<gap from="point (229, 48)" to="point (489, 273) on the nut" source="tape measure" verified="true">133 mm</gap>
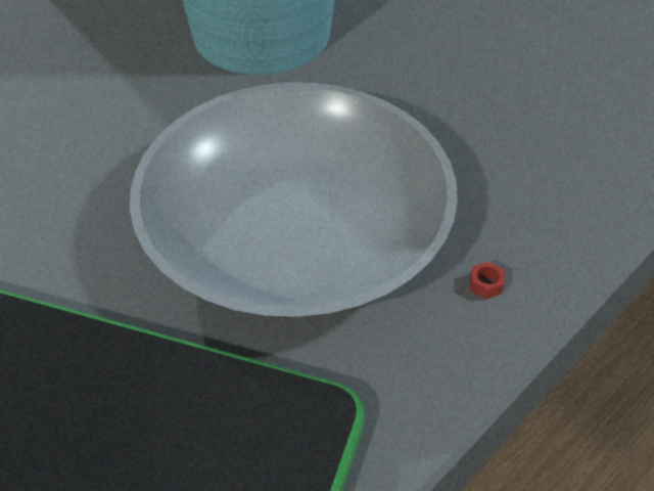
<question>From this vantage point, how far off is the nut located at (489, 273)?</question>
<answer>Depth: 277 mm.</answer>
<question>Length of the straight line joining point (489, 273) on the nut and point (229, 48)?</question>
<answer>133 mm</answer>
